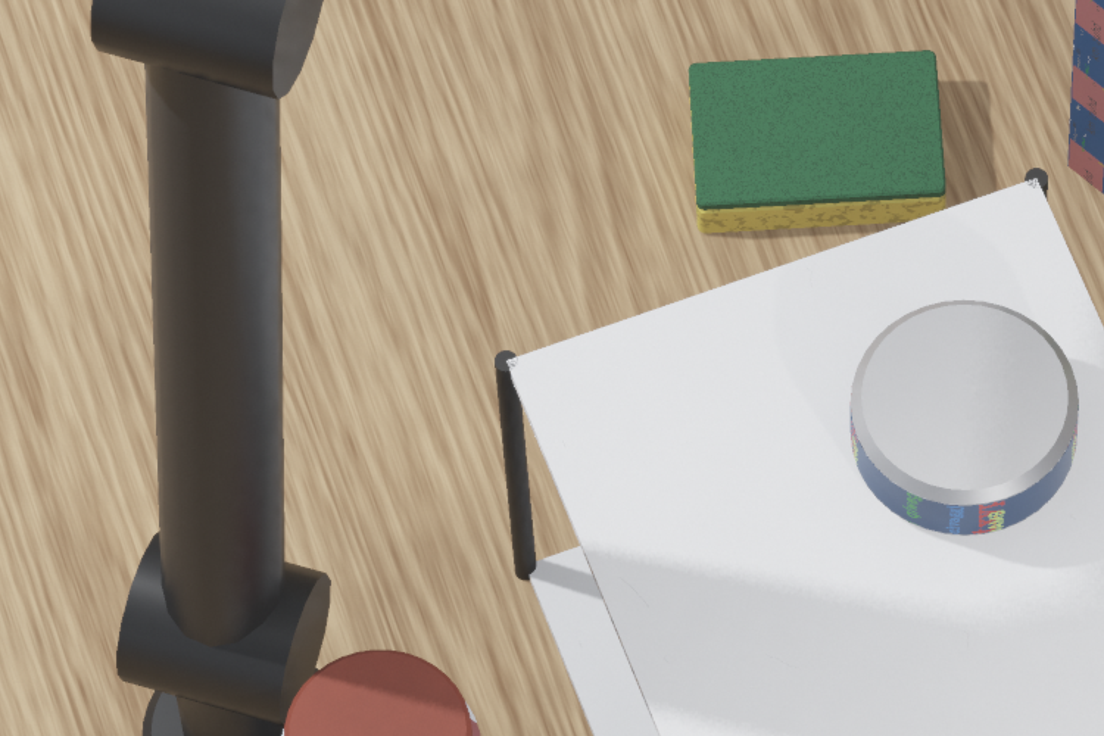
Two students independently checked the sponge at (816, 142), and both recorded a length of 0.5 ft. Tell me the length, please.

0.5 ft

